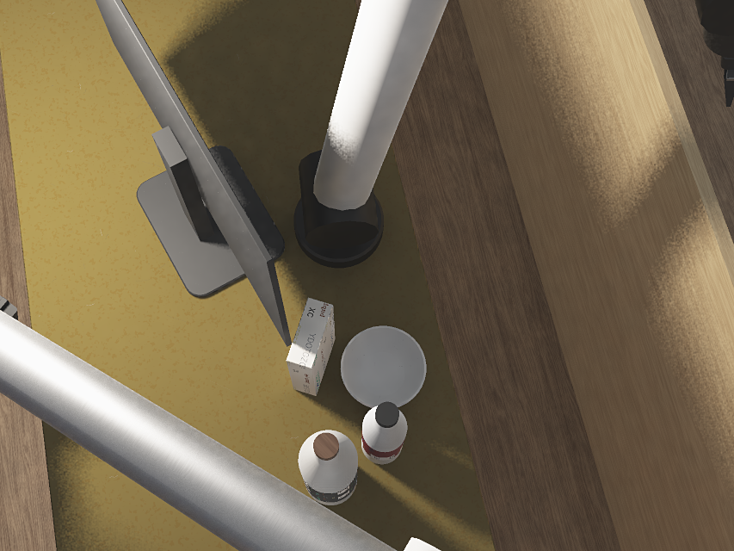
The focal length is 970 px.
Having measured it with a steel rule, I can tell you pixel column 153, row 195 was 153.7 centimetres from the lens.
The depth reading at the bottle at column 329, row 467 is 117.9 centimetres.
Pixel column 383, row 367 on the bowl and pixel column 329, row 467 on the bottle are 30.4 centimetres apart.
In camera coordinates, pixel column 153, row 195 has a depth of 153.7 centimetres.
